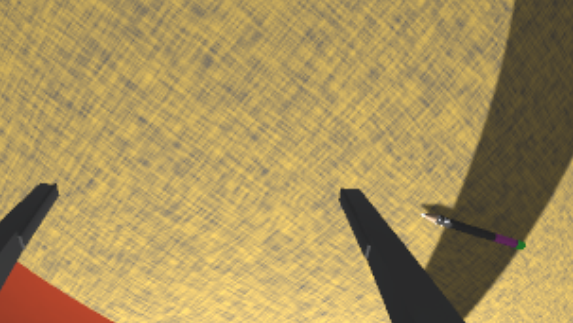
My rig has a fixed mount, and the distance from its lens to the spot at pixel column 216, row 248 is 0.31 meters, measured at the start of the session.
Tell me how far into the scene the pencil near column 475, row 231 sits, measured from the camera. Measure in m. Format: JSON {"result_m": 0.329}
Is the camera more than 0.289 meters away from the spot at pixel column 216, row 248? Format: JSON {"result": true}
